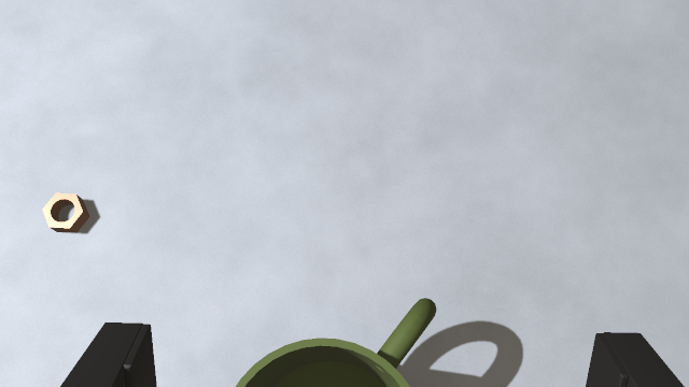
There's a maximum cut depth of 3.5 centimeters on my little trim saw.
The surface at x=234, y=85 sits 40 centimeters from the camera.
